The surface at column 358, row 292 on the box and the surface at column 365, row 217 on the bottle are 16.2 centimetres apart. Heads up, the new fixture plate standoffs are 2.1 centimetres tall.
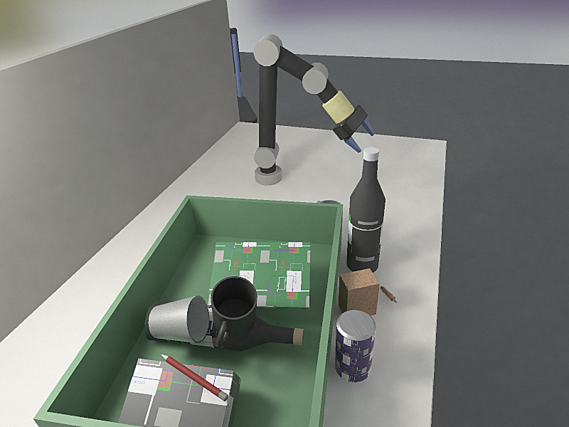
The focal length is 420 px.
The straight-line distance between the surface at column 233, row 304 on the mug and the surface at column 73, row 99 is 59.6 centimetres.
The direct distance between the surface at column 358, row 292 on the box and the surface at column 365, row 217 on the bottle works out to 16.2 centimetres.
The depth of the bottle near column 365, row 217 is 89 centimetres.
